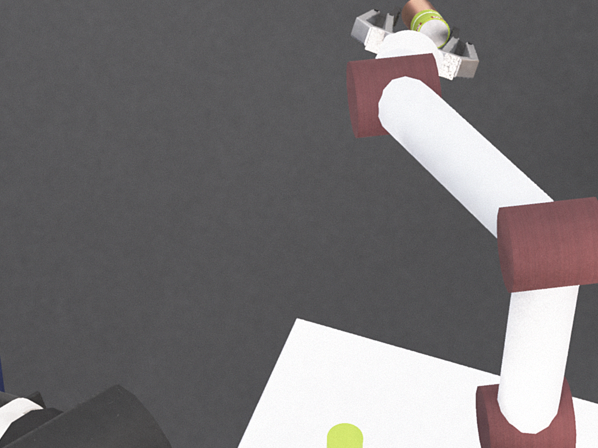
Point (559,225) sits 2.2 m from the camera.
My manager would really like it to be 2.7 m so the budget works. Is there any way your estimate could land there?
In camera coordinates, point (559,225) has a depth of 2.2 m.
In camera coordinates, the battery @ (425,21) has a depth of 2.75 m.
